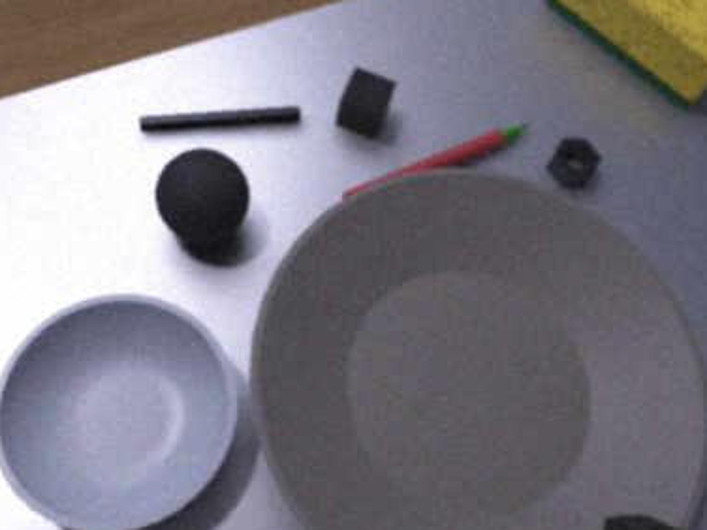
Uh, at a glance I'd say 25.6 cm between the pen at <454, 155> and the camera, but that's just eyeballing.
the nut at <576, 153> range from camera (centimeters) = 34.7
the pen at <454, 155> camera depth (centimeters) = 33.3
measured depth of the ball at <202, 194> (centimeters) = 27.7
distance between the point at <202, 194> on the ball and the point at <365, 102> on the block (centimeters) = 8.7
